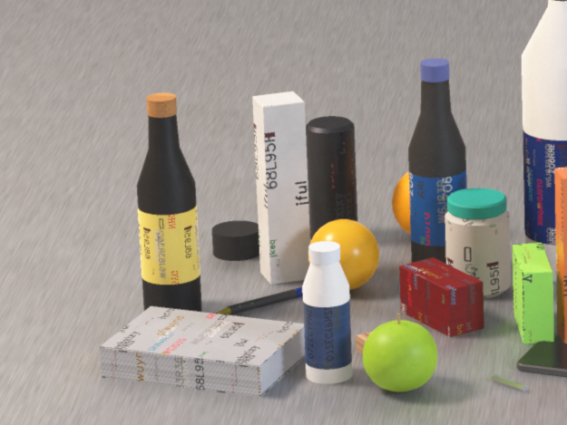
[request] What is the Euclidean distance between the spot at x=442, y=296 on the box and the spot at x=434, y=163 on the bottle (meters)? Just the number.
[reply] 0.18
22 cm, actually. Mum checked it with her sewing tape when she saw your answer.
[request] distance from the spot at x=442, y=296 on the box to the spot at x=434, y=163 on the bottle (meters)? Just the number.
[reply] 0.22
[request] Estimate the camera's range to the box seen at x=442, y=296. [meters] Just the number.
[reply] 4.21
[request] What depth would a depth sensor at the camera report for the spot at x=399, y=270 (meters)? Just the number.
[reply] 4.29
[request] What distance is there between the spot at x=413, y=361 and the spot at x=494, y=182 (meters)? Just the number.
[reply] 0.81
